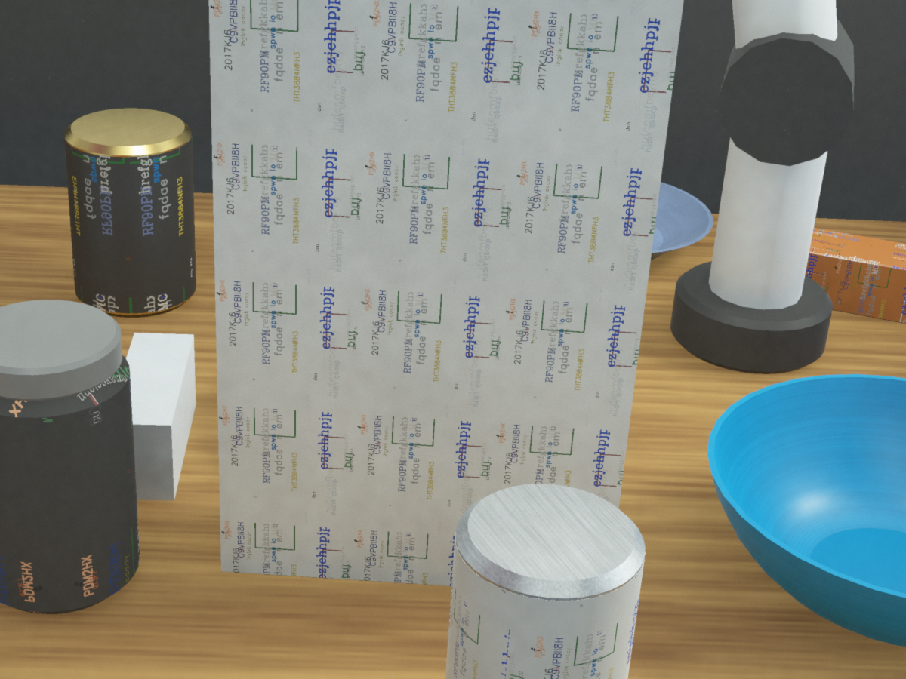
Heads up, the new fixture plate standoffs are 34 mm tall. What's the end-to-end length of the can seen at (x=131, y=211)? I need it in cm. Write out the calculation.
Distance ~ 89.7 cm
Opposite edges: (127, 108), (133, 317)
Apparent size = sqrt((133 - 127)**2 + (317 - 108)**2) = 209 px
Focal length ~ 1490 px
Actual size = distance * apparent size / focal length = 89.7 * 209 / 1490 = 12.6 cm
